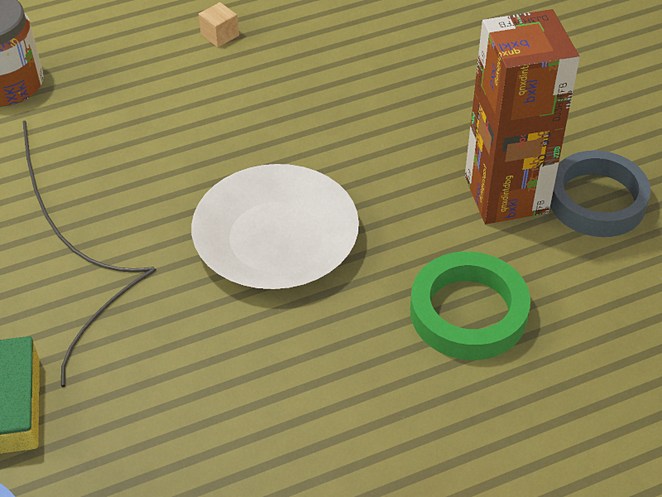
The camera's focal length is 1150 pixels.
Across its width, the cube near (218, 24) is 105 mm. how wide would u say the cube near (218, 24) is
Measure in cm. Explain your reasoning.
True span: about 10.5 cm (as stated)
So the width is 10.5 cm.
